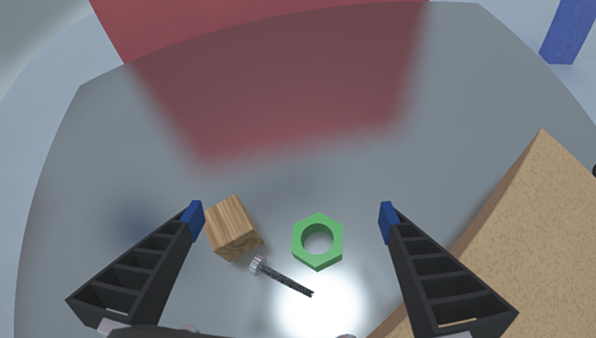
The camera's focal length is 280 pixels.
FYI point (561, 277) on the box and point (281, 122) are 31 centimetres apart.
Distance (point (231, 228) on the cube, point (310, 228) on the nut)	7 centimetres
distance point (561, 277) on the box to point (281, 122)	31 centimetres
